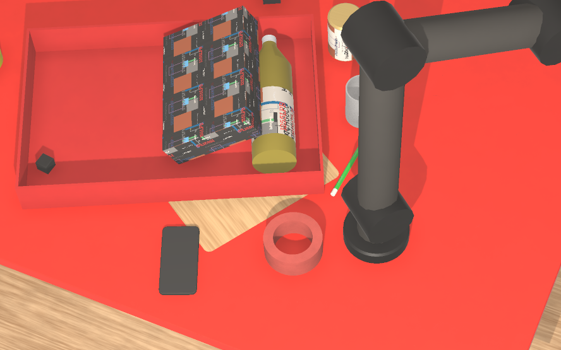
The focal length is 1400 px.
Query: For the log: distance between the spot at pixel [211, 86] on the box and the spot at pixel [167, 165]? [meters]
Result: My estimate is 0.18 m.
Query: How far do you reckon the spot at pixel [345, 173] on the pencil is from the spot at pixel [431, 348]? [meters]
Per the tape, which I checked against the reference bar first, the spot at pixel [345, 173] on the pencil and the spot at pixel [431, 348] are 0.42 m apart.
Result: 0.42 m
